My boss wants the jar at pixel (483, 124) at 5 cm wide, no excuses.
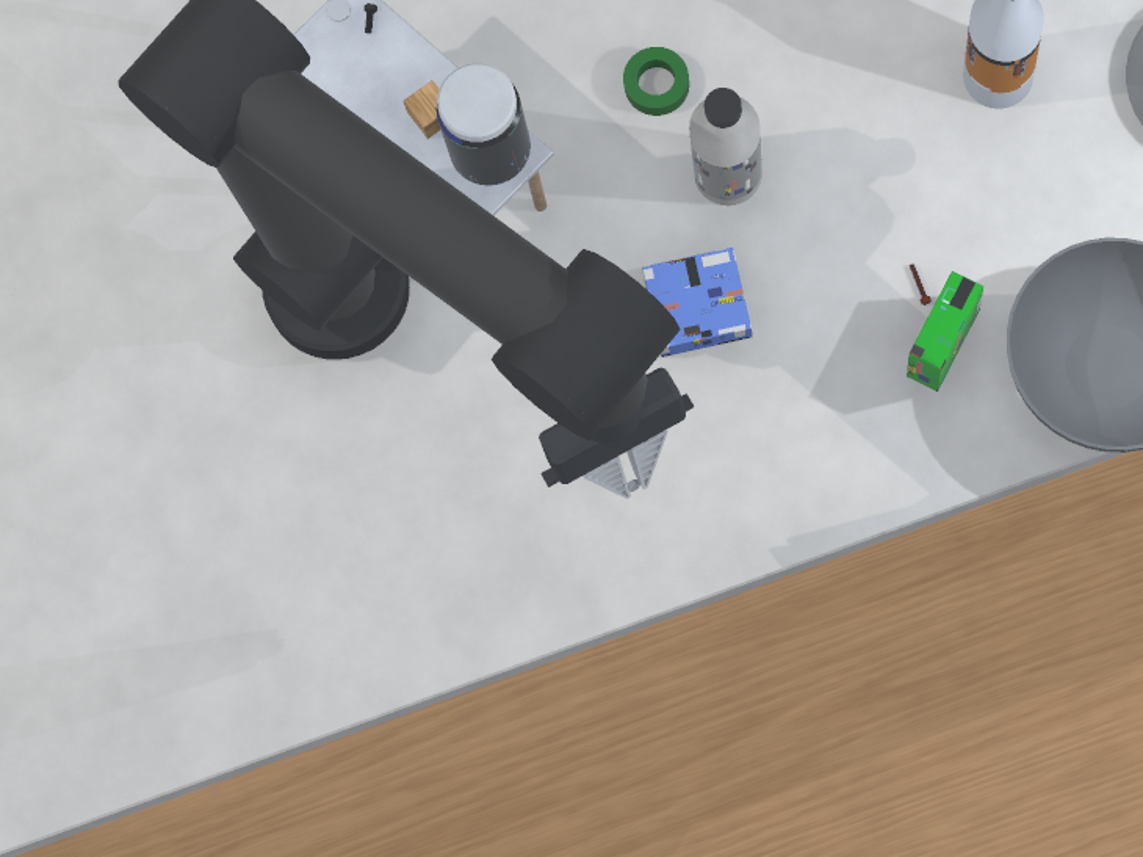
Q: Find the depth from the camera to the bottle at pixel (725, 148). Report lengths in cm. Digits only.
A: 267
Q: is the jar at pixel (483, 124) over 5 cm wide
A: yes
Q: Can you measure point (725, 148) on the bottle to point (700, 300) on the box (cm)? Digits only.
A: 14
